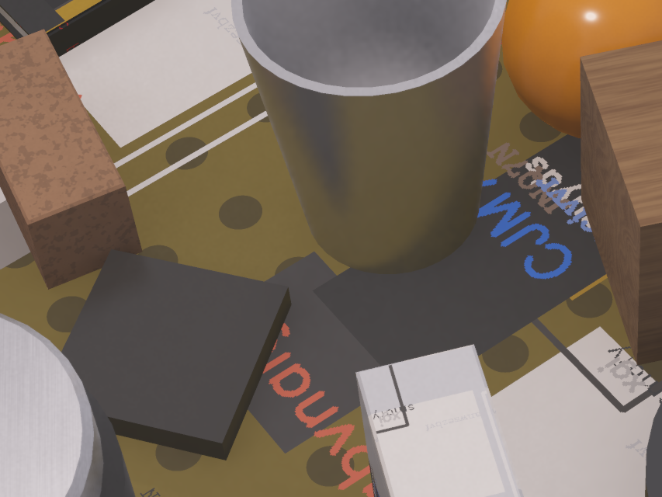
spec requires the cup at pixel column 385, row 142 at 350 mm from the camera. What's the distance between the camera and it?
596 mm

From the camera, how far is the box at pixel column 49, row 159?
652 mm

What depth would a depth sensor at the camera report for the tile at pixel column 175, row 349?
634 mm

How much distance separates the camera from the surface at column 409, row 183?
615 mm

